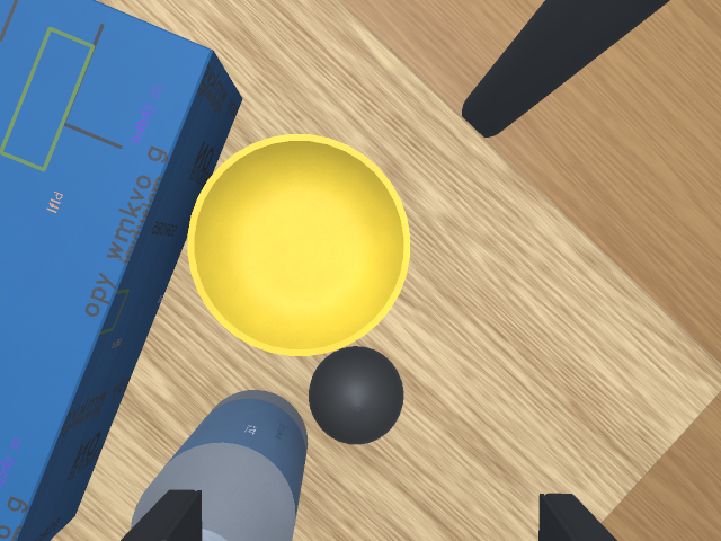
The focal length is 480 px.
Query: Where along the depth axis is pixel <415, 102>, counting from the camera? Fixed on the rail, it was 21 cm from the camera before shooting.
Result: 21 cm.
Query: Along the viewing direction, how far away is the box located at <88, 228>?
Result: 15.7 cm.
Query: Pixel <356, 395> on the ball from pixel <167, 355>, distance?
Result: 8.9 cm.
